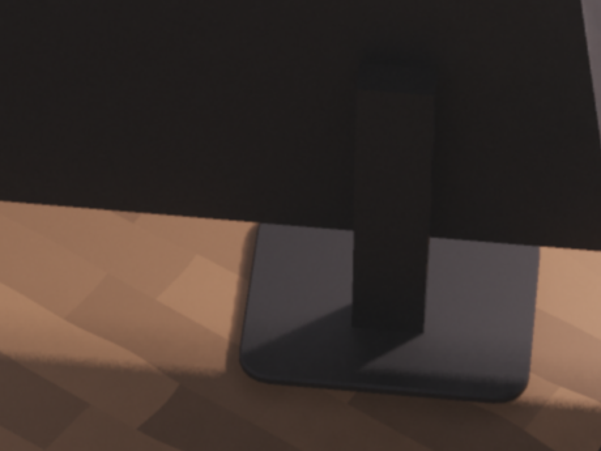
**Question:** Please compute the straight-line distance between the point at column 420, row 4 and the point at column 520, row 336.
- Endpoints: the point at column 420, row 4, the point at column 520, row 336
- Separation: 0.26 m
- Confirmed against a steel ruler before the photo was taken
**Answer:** A straight line from the point at column 420, row 4 to the point at column 520, row 336 would be 0.26 m long.

